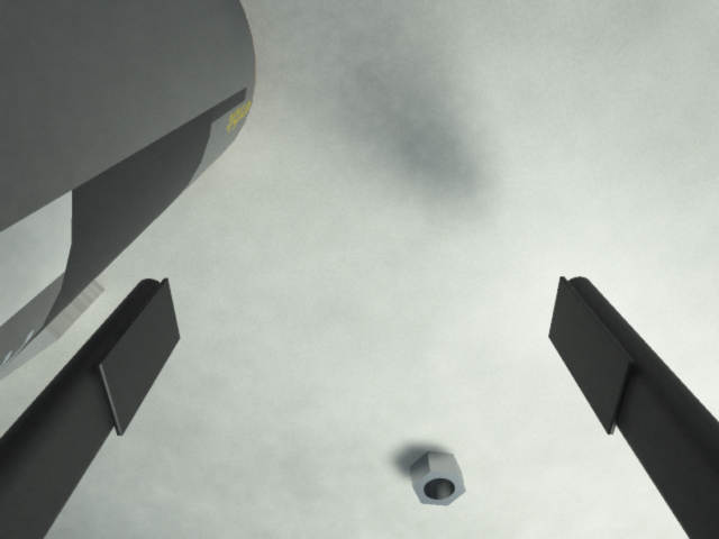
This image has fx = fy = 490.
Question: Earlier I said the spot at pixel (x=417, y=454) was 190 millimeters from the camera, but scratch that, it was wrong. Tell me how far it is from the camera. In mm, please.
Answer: about 201 millimeters

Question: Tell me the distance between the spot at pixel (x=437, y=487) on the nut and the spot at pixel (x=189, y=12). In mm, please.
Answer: about 192 millimeters

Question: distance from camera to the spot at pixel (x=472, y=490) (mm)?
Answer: about 211 millimeters

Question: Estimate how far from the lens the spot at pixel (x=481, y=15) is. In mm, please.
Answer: about 128 millimeters

